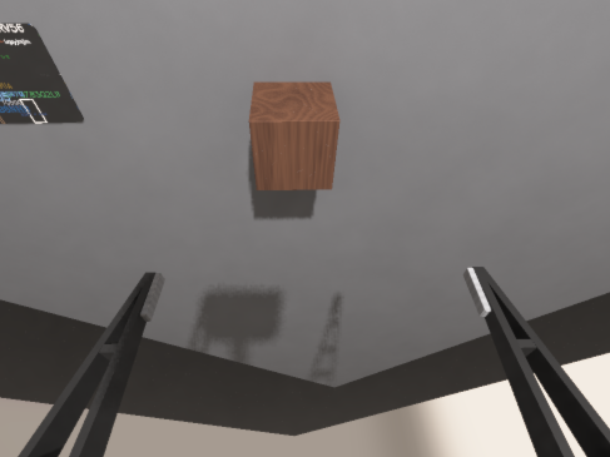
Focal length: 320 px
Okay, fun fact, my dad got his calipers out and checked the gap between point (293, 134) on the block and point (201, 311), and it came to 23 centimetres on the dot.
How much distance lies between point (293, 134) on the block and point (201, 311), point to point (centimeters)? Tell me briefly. Straight line: 23 centimetres.
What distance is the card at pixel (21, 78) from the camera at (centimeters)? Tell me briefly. It's 14.1 centimetres away.
